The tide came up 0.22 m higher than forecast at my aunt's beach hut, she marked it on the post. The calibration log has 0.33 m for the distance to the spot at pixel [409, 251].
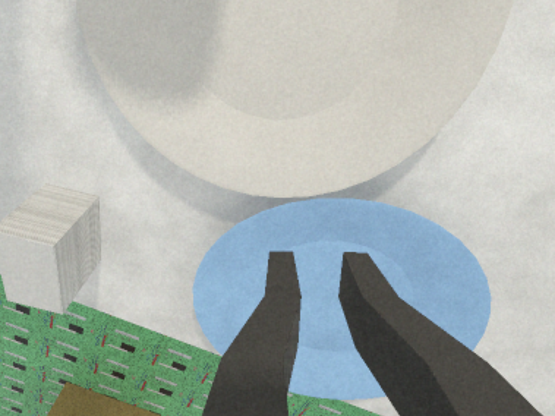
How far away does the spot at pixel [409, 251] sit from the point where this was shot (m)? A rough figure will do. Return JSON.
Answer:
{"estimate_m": 0.33}
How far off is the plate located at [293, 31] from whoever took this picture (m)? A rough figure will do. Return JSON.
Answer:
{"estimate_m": 0.24}
